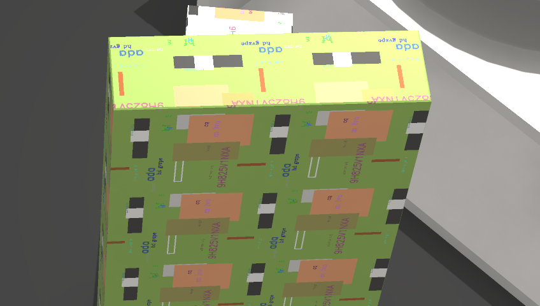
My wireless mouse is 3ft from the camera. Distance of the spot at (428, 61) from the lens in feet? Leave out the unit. 5
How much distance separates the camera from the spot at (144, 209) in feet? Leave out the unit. 4
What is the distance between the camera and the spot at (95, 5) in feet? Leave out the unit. 5.1
